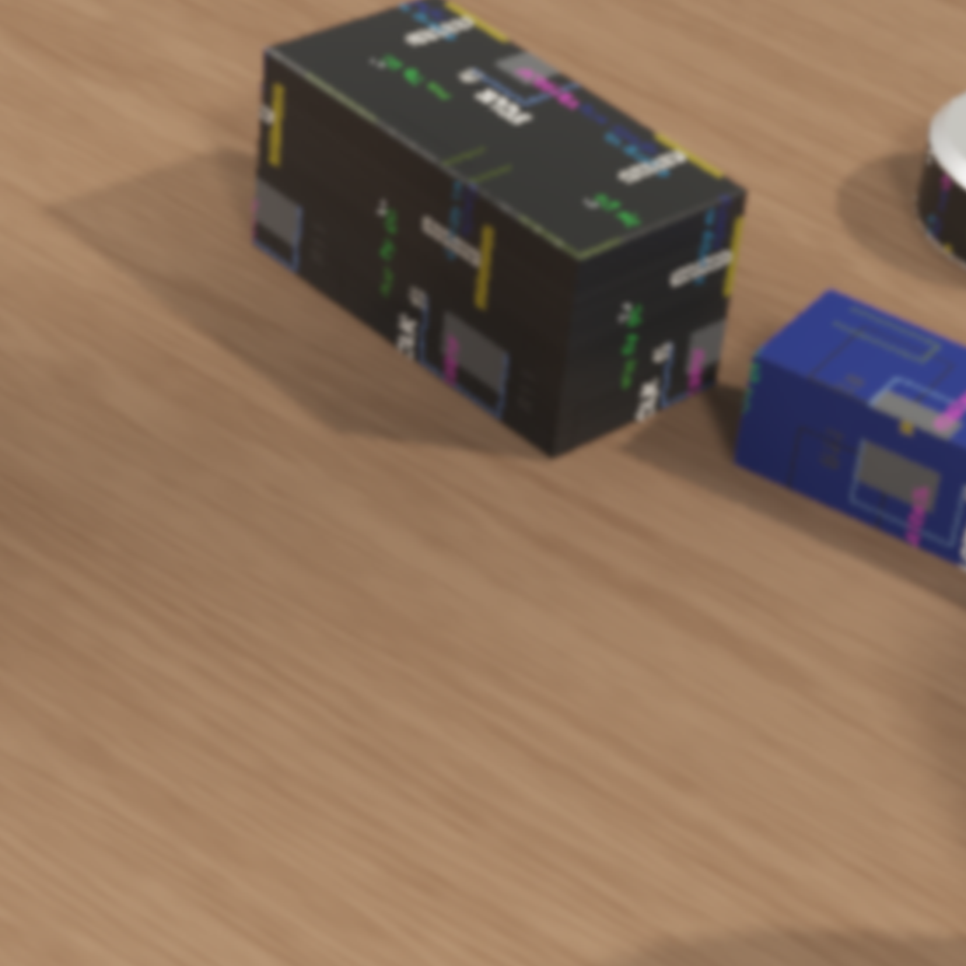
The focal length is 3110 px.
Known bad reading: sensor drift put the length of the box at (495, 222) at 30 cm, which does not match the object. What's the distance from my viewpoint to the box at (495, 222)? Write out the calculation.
Real size ≈ 15.3 cm
Endpoints: (265, 82), (718, 367)
Size in pixels = √((718 − 265)² + (367 − 82)²) = 535 px
Distance from the camera = focal length × real size / size in pixels = 3110 × 15.3 / 535 = 88.9 cm
